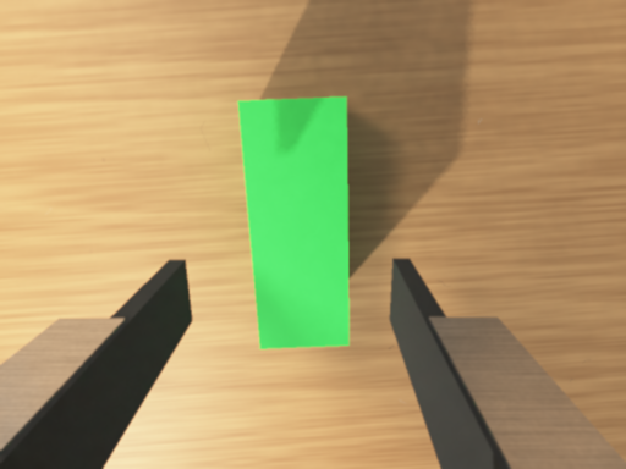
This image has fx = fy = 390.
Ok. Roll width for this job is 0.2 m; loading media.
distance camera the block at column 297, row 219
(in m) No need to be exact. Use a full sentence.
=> The distance between the lens and the block at column 297, row 219 is 0.16 m.
